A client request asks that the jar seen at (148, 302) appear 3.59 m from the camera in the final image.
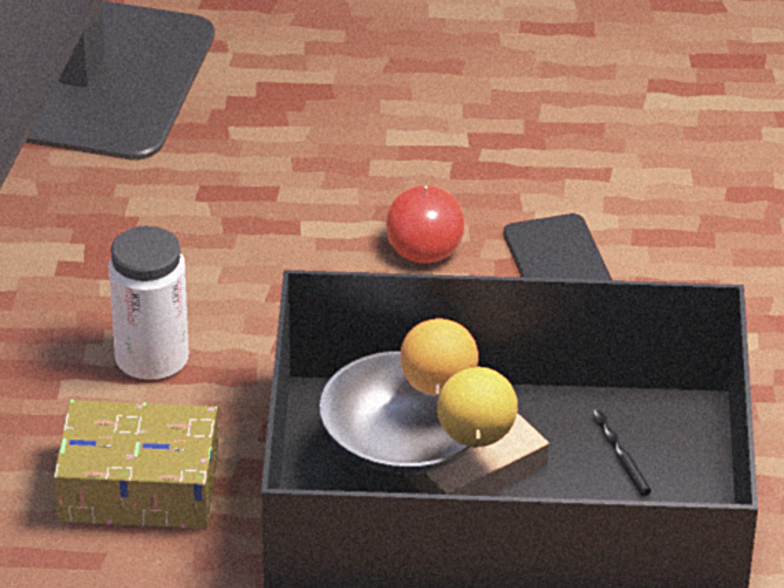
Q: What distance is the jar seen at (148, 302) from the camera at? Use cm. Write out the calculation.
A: Physical size ≈ 6.2 cm
Opposite edges: (112, 304), (186, 300)
Size in the image = sqrt((186 - 112)^2 + (304 - 300)^2) = 74 px
Focal length ≈ 3200 px
Distance from the camera = focal length * physical size / size in the image = 3200 * 6.2 / 74 = 268.1 cm
